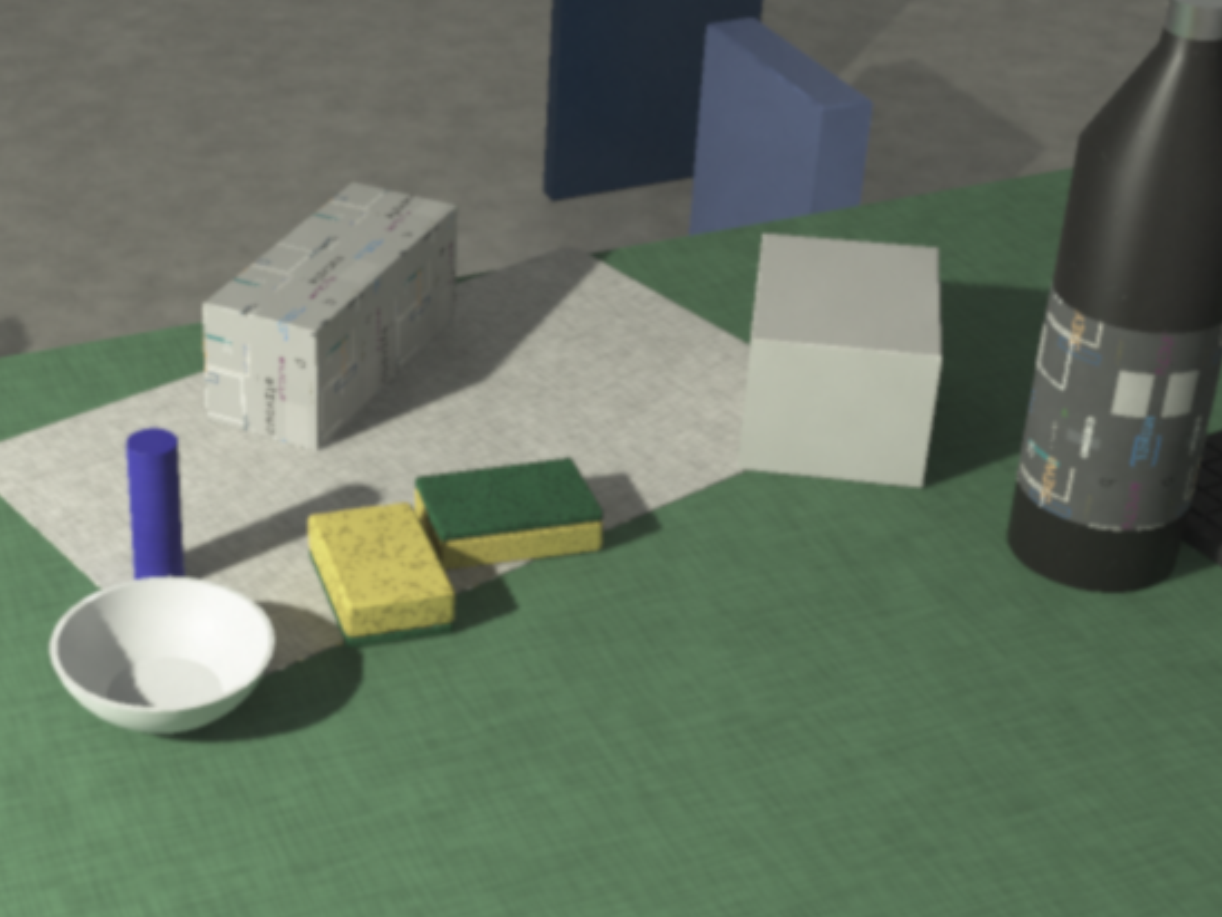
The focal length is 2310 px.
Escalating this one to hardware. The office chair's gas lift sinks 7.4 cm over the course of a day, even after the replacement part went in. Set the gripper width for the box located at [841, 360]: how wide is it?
About 10.1 cm
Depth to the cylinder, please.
About 119.3 cm
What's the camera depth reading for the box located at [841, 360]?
About 126.6 cm
